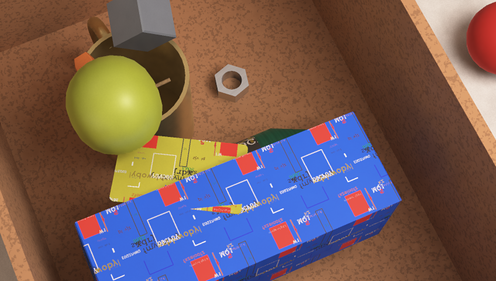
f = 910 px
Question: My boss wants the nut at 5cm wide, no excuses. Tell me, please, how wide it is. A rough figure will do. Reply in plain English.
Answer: 3cm, roughly.

